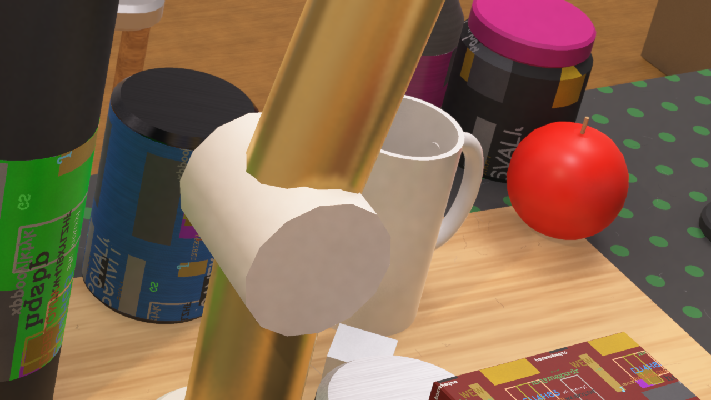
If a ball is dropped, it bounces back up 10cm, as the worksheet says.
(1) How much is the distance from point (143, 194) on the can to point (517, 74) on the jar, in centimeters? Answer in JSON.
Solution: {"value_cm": 28.3}
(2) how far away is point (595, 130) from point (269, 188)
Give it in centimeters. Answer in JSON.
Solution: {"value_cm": 38.8}
